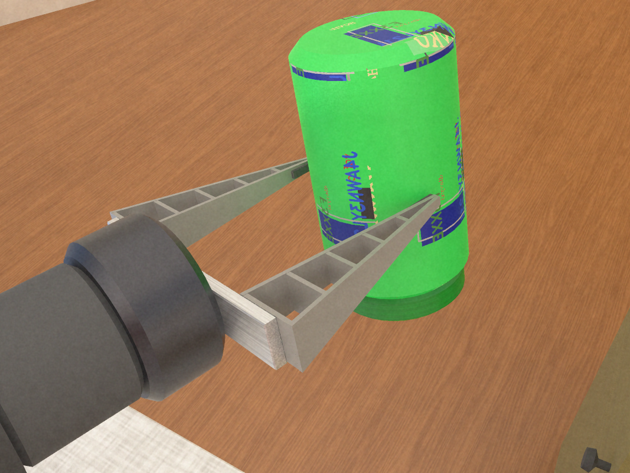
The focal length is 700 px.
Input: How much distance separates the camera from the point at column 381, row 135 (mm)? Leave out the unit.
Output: 318
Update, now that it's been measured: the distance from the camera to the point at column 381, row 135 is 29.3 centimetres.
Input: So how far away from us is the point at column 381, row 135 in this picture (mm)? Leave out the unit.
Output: 293
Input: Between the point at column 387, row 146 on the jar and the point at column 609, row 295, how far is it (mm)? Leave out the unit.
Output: 1347
